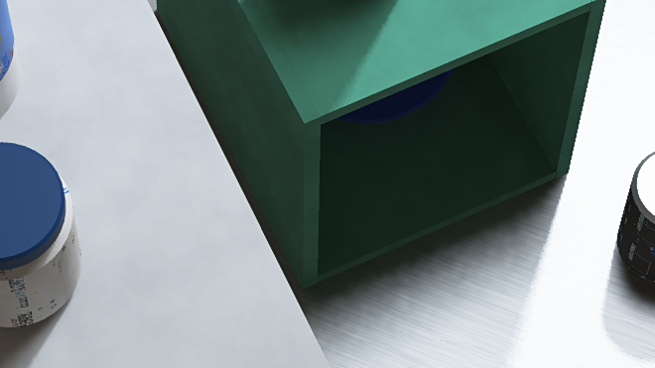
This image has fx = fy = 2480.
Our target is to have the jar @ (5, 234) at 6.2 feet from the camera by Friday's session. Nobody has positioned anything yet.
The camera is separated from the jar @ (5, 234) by 4.7 feet.
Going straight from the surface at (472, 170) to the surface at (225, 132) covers 0.7 feet.
